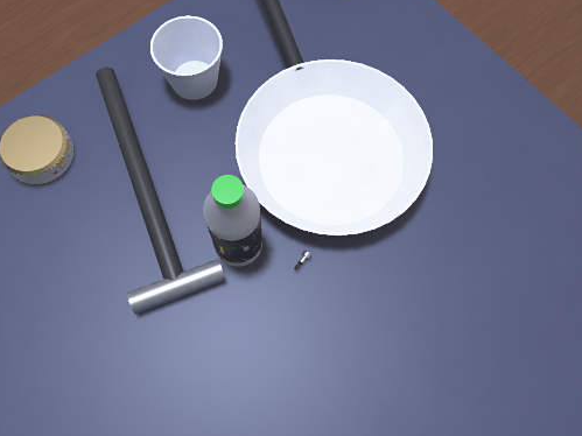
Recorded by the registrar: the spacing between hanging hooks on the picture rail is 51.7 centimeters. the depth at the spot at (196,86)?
73 centimeters or so.
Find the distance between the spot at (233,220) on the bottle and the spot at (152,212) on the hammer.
They're about 15.9 centimeters apart.
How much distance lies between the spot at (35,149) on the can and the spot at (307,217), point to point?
That's roughly 34.4 centimeters.
